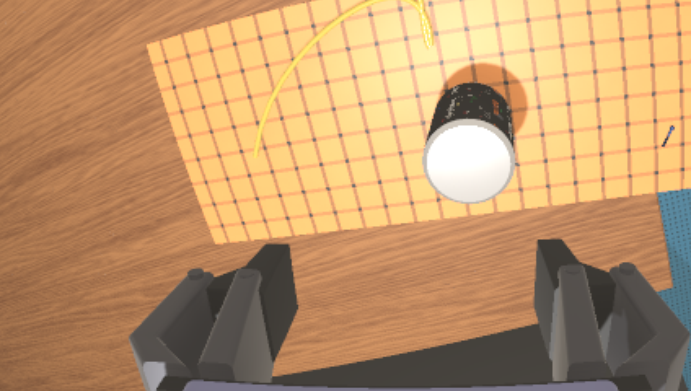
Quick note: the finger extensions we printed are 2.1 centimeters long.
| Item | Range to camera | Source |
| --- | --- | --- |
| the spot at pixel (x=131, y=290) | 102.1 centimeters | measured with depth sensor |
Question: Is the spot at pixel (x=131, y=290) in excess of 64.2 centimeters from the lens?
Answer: yes

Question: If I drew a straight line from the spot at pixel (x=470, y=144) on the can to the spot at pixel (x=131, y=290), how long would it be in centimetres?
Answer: 72.7 centimeters

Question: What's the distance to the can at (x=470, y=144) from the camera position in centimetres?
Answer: Depth: 58.5 centimeters.

